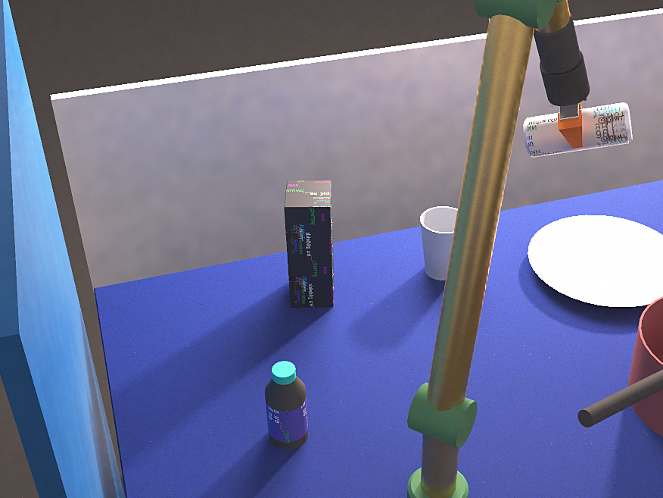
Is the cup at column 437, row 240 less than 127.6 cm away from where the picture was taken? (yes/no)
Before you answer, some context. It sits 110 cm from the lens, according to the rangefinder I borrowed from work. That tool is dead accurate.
yes

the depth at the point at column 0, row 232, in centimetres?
approximately 56.9 cm

